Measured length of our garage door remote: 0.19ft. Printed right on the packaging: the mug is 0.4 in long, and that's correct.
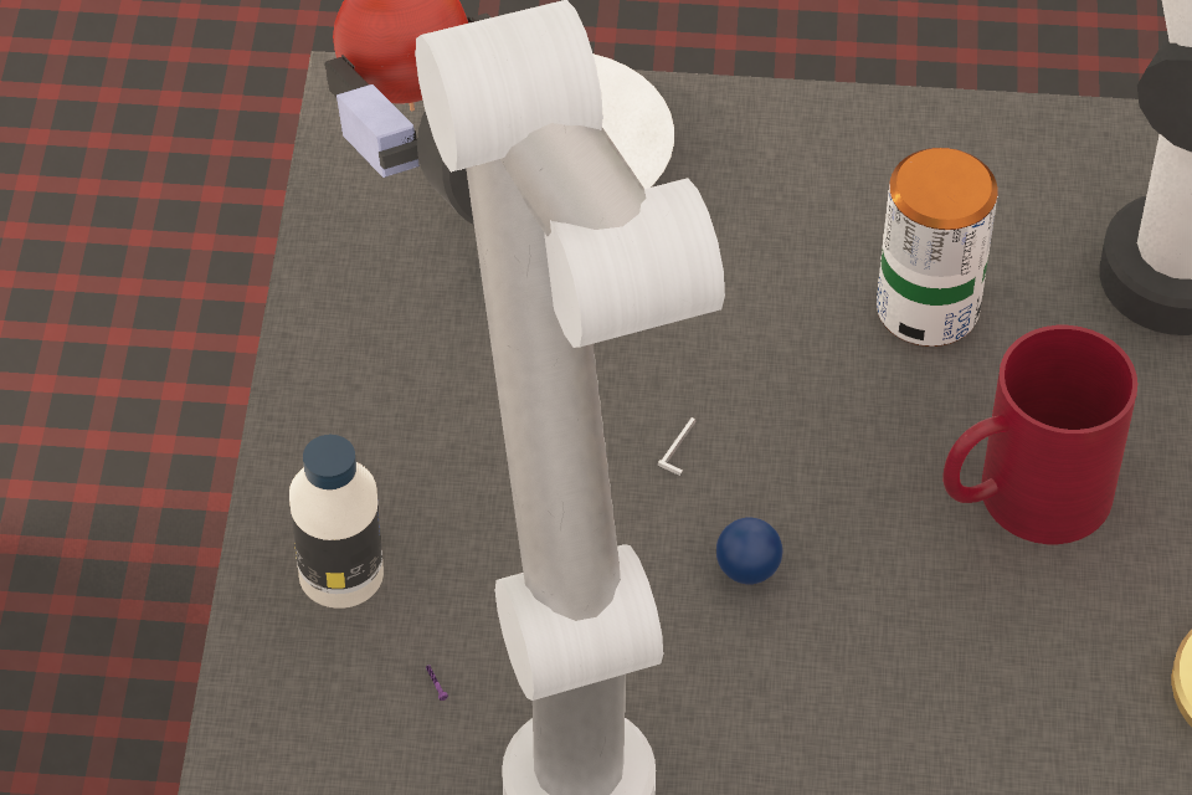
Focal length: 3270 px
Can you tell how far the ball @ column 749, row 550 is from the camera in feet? 6.3ft.
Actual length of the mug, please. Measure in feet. It looks closer to 0.4ft, so I'd double-check that 0.4 in.
